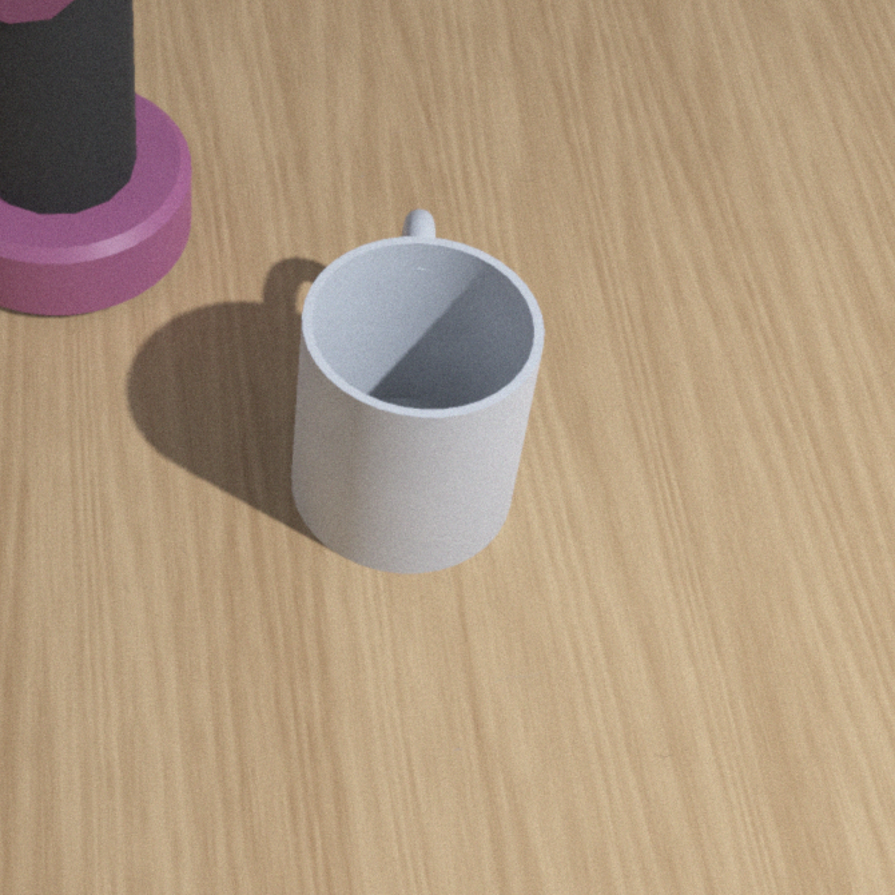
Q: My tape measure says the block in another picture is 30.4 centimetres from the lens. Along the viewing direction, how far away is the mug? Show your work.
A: Physical span ~ 7.2 cm
Endpoints: (300, 369), (528, 416)
Span in the image = sqrt((528 - 300)**2 + (416 - 369)**2) = 233 px
Focal length ~ 2060 px
Depth = focal length * physical span / span in the image = 2060 * 7.2 / 233 = 63.7 cm
